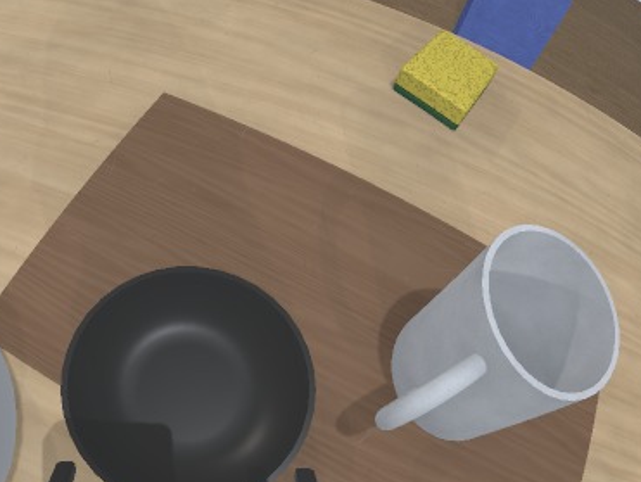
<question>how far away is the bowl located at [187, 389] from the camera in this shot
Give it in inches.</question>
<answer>8.8 inches</answer>
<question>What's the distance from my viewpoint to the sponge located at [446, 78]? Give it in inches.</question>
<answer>14.4 inches</answer>
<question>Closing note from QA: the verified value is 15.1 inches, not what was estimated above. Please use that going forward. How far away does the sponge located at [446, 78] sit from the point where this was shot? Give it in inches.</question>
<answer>15.1 inches</answer>
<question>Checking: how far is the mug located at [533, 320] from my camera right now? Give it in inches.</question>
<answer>10.4 inches</answer>
